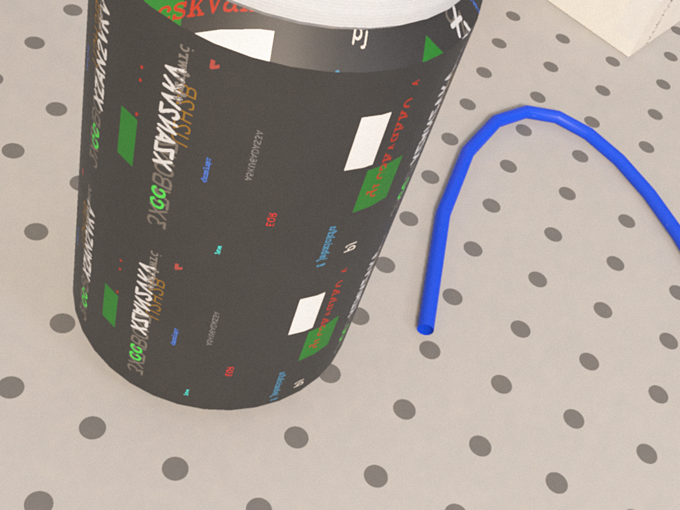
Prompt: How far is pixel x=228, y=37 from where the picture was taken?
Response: About 15.8 cm.

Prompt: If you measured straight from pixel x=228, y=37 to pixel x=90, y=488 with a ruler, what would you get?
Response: Close to 11.9 cm.

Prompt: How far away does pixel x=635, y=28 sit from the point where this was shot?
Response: Around 39 cm.

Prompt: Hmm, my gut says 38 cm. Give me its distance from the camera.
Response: Looks like 39 cm.

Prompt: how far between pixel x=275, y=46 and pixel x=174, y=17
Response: Roughly 1.7 cm in a straight line.

